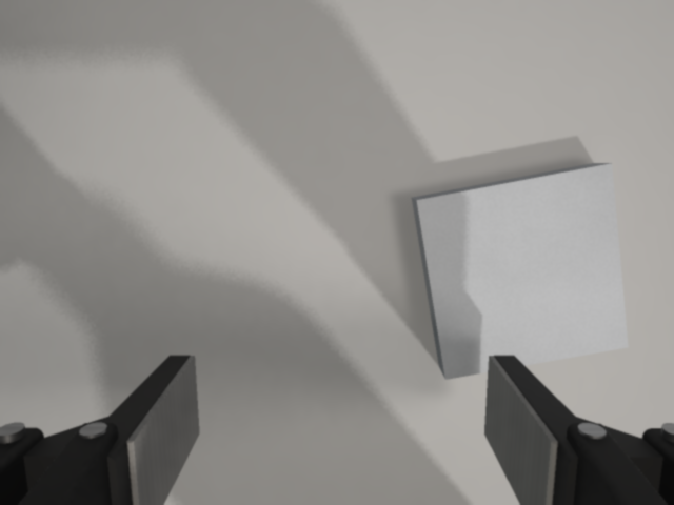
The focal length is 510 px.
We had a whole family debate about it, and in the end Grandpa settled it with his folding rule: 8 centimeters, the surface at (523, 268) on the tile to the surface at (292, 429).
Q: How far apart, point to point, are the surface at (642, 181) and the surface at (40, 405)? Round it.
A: ~18 centimeters
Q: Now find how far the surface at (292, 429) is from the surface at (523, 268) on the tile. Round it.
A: 8 centimeters
